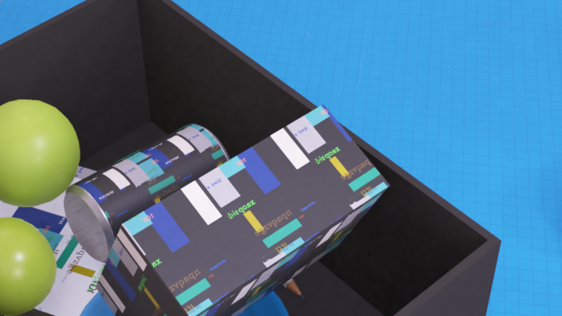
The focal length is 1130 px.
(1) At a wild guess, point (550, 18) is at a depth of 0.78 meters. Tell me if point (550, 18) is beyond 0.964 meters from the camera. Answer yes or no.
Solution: yes
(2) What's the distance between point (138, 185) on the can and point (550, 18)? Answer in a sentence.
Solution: The segment joining point (138, 185) on the can and point (550, 18) has a length of 0.542 meters.
